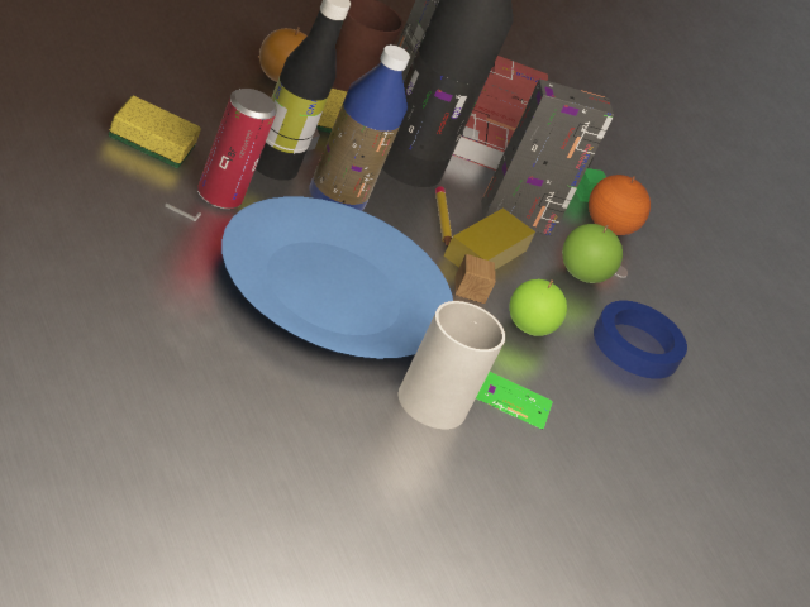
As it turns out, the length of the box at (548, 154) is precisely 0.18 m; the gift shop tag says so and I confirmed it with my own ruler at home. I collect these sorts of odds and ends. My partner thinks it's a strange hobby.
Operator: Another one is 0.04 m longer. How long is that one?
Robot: 0.22 m
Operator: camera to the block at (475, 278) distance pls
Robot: 2.16 m
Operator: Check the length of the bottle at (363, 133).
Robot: 0.2 m
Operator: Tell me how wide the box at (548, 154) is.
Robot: 0.1 m
